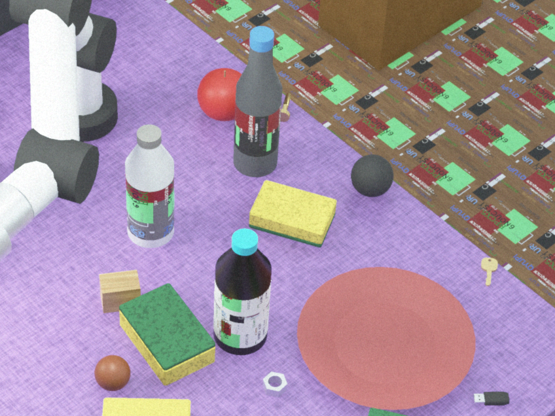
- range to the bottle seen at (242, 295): 191cm.
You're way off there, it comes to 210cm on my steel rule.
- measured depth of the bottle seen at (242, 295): 210cm.
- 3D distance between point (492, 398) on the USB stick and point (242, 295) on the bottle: 36cm.
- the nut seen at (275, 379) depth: 216cm.
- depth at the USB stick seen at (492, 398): 215cm.
